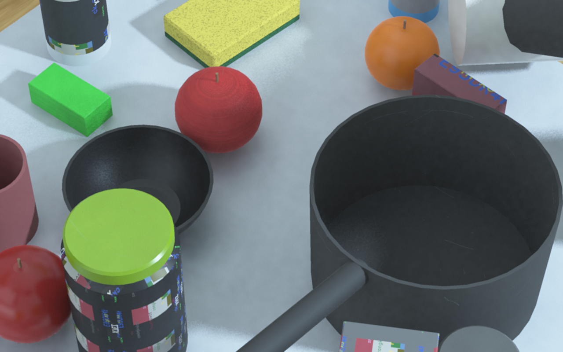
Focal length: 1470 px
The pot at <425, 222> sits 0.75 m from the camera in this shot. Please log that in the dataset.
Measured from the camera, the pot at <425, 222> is 0.75 m away.
